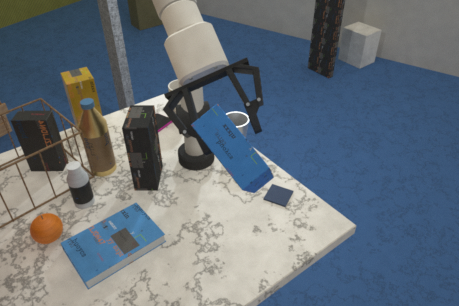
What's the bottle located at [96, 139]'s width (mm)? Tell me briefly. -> Probably around 58 mm.
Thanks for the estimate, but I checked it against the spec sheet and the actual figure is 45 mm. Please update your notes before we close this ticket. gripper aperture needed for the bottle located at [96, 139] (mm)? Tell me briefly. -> 45 mm
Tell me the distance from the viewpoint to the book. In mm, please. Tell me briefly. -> 646 mm from the camera.
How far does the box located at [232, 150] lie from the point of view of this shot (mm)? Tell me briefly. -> The depth is 332 mm.
